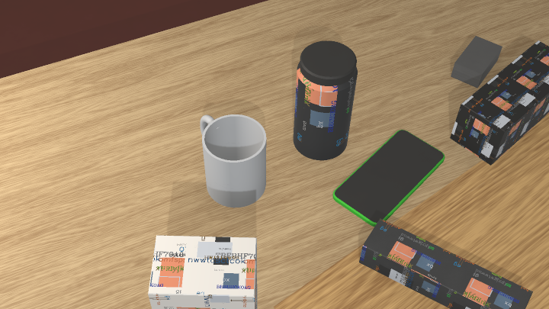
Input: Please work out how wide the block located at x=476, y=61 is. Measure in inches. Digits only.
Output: 1.9
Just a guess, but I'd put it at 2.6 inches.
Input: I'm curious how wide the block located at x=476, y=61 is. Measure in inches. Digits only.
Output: 1.9
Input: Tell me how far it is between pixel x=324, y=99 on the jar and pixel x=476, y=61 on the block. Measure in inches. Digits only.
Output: 11.9
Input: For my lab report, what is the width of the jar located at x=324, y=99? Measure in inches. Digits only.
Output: 2.8
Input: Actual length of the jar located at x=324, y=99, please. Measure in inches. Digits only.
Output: 6.2
